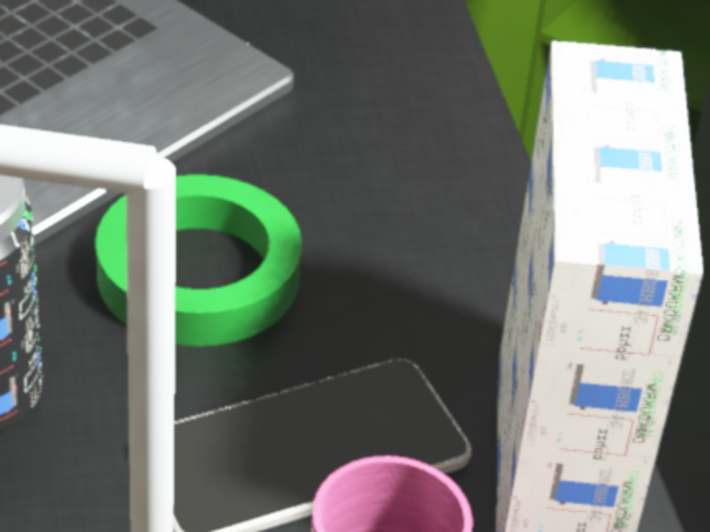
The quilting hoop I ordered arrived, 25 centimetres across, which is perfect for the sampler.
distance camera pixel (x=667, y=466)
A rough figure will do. 180 centimetres
